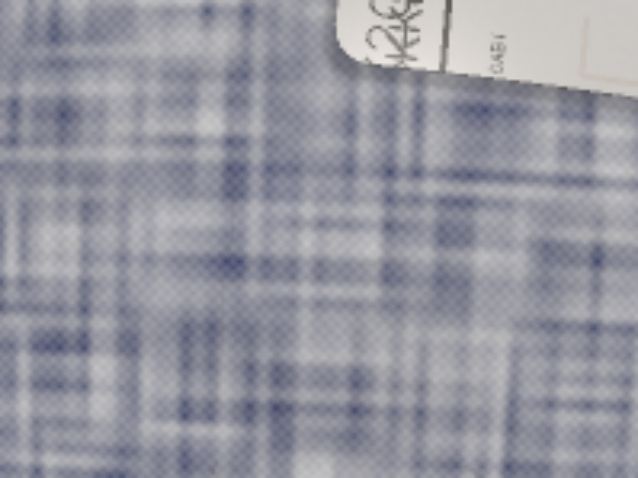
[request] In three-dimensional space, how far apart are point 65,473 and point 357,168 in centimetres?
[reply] Approximately 4 cm.
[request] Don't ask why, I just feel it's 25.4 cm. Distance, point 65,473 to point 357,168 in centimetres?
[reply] Approximately 4 cm.
